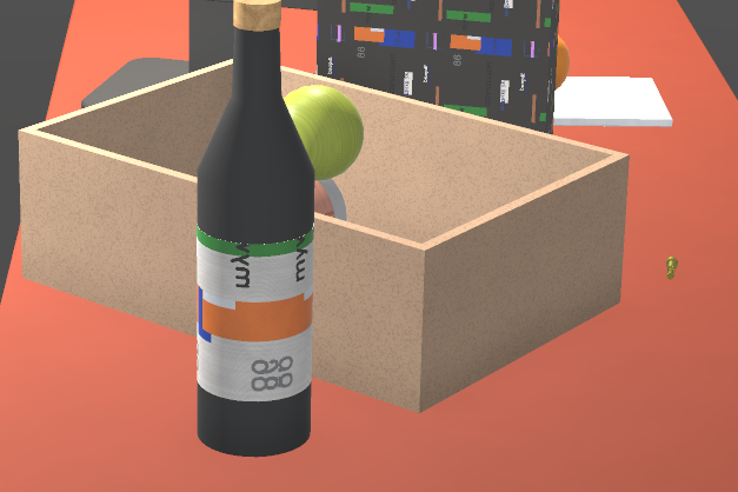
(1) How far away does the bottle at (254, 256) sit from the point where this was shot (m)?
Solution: 1.56 metres.
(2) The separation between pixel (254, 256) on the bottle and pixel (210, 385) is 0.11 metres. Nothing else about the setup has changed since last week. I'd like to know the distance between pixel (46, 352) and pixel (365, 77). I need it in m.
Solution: 0.42 metres.
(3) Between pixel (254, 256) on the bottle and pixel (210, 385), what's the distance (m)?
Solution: 0.11 metres.
